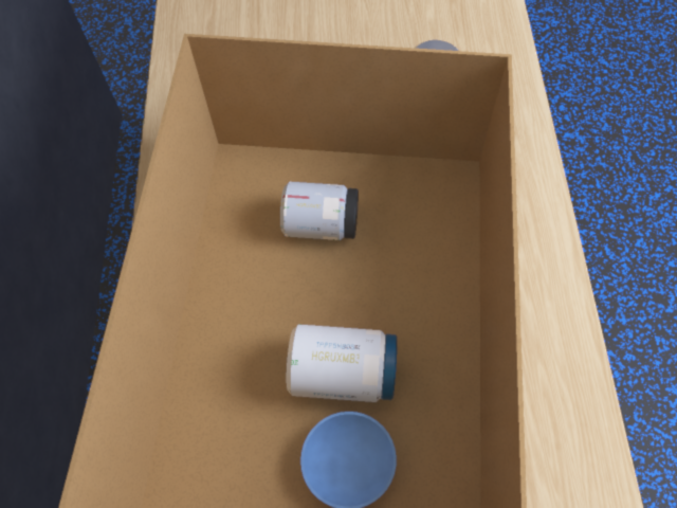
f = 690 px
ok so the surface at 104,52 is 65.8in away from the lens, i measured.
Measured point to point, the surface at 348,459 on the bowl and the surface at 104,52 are 53.8in apart.
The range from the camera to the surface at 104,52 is 65.8in.
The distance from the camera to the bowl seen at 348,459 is 24.6in.
